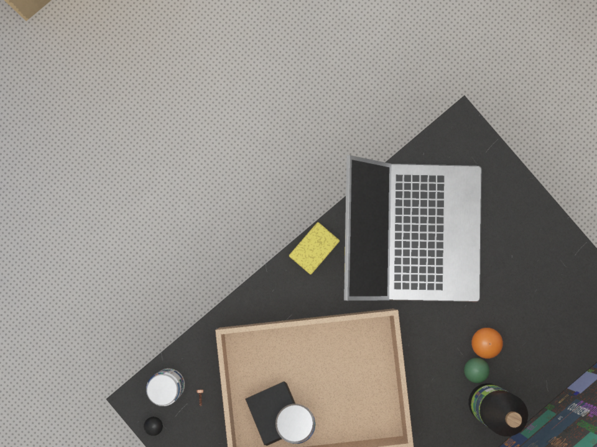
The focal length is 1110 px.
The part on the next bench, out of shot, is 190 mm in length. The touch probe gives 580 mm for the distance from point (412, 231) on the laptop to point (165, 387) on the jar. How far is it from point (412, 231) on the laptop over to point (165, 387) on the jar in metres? 0.58
